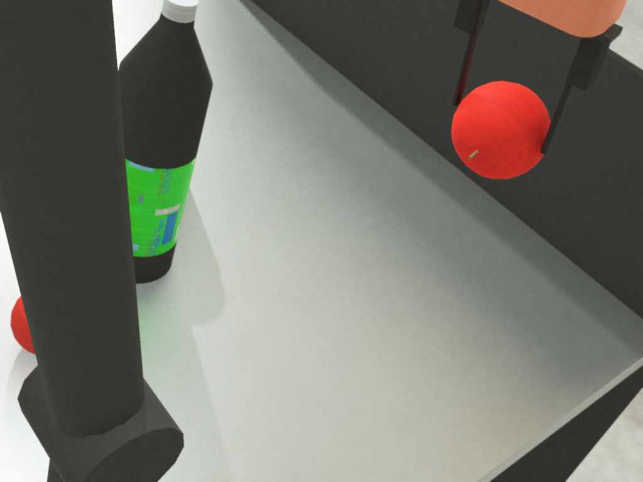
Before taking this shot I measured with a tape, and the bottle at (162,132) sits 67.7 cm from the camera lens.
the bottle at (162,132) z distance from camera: 67.7 cm
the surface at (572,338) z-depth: 91.1 cm
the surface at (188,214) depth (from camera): 88.4 cm
